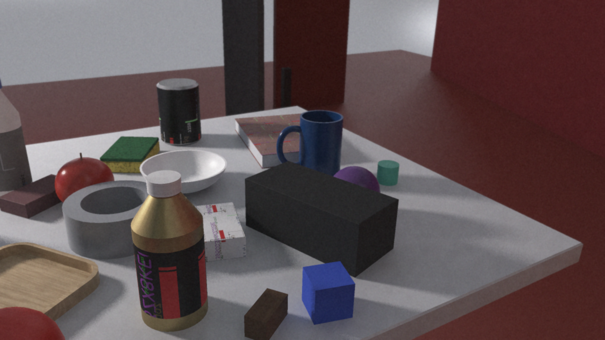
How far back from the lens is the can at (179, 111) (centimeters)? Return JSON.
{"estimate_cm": 90.3}

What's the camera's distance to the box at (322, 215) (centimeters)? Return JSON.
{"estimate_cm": 57}

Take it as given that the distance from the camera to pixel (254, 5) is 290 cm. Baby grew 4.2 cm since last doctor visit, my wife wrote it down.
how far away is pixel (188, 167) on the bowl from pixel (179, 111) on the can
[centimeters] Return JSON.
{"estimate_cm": 13.8}

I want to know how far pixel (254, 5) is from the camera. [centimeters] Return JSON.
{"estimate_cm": 290}

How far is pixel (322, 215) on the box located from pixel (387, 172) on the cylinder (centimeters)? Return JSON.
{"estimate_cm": 24.4}

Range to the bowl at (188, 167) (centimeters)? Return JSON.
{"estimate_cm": 80.9}

